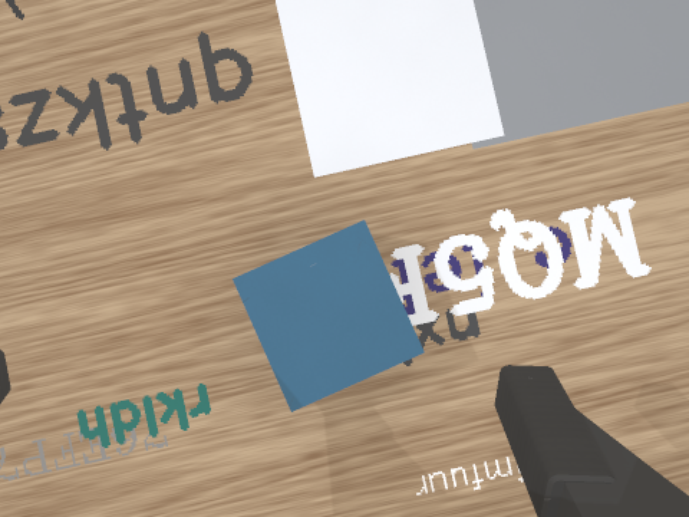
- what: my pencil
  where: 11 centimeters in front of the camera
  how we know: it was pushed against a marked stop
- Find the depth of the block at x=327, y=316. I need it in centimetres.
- 17.7 centimeters
